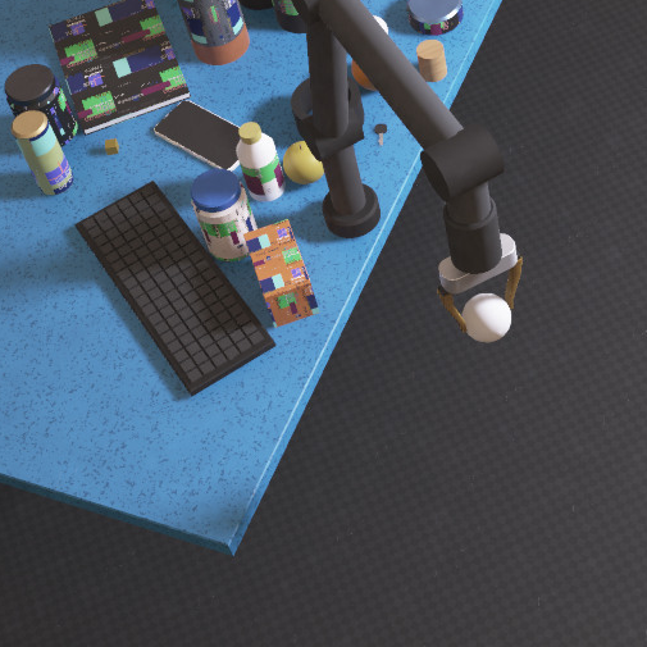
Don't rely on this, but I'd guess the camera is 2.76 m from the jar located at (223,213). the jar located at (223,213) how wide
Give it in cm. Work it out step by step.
Distance from the camera ≈ 208.7 cm
Edge pixels: (199, 223), (249, 206)
Span in pixels = √((249 − 199)² + (223 − 206)²) = 53 px
Focal length ≈ 1550 px
Physical span = distance from the camera × span in pixels / focal length = 208.7 × 53 / 1550 = 7.1 cm
